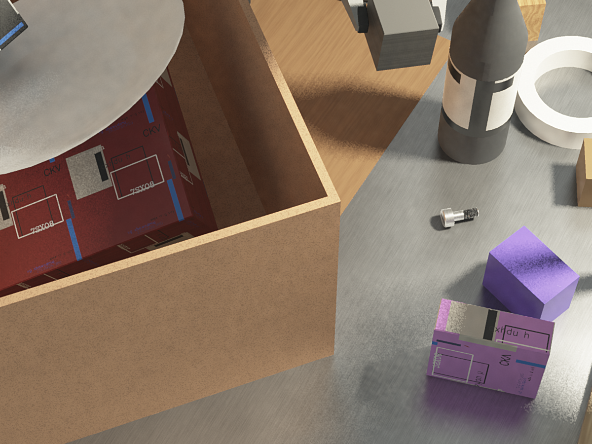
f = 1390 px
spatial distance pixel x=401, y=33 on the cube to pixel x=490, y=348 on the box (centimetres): 28.8
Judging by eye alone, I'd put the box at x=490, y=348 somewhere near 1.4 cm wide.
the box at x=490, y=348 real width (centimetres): 8.6
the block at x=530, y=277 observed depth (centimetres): 107.9
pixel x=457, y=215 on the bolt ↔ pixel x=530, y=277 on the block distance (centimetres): 10.3
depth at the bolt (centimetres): 115.6
